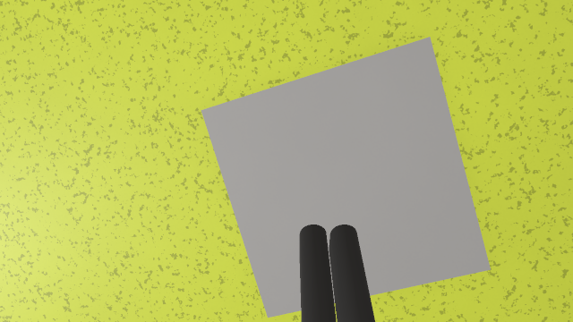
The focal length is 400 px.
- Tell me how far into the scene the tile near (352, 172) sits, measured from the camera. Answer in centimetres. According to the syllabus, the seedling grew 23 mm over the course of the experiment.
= 15.4
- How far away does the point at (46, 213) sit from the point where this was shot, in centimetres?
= 17.7
